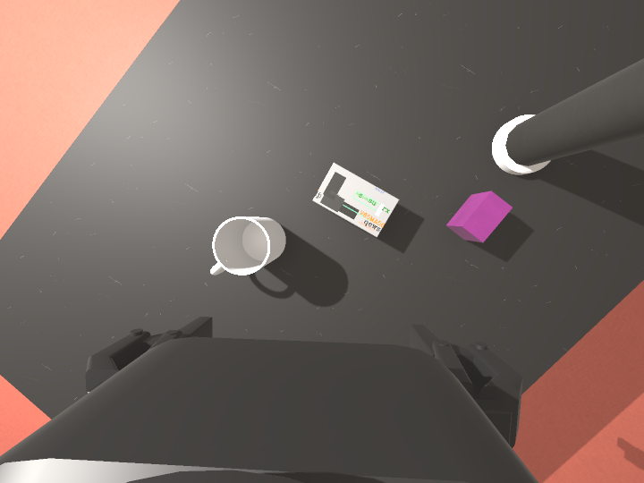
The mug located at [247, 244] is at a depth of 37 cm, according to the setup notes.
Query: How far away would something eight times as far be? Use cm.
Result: 296 cm.
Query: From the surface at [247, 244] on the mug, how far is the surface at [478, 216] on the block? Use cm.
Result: Approx. 27.9 cm.
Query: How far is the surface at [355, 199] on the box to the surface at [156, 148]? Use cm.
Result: Approx. 27.1 cm.
